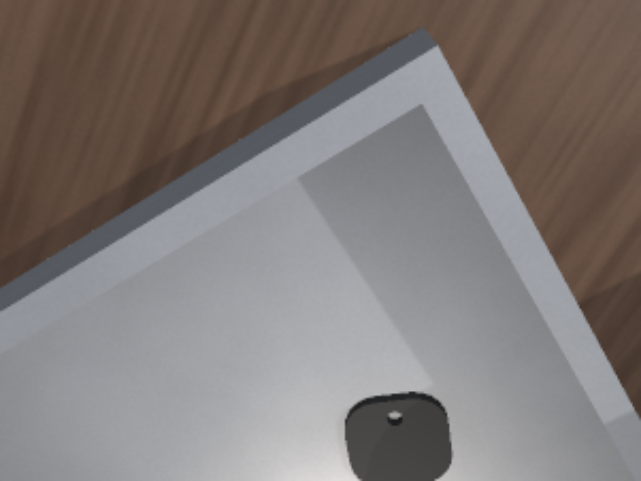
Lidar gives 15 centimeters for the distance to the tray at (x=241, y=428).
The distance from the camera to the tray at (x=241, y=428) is 15 centimeters.
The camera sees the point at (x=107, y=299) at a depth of 14.1 centimeters.
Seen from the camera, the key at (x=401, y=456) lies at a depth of 14.6 centimeters.
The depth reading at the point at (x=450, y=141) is 9 centimeters.
